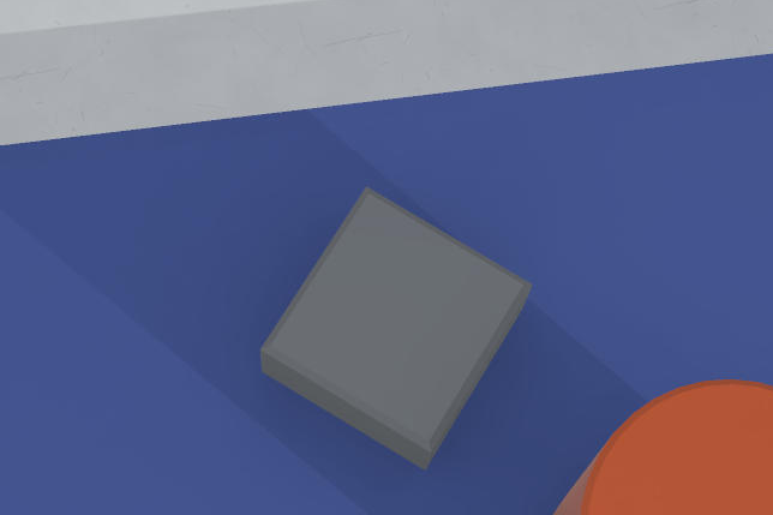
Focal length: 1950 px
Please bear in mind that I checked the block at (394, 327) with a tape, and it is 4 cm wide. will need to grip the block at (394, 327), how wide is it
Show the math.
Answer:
Physical size ≈ 4.0 cm, as given
There's nothing to calculate: the width is 4.0 cm.
